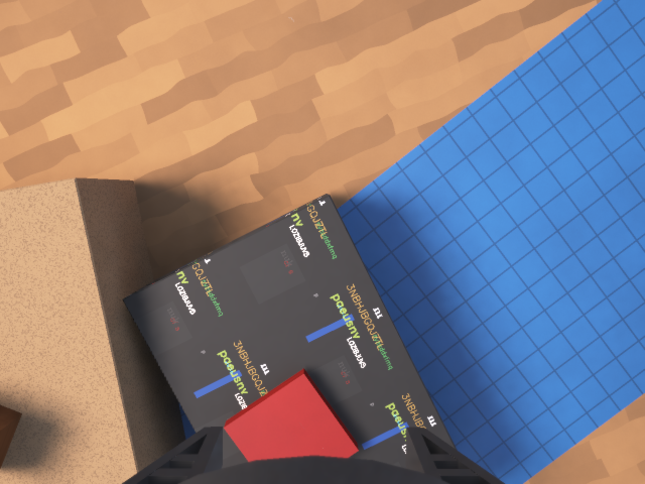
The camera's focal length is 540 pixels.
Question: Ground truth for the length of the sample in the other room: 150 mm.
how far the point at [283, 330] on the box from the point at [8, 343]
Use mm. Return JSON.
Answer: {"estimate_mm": 148}

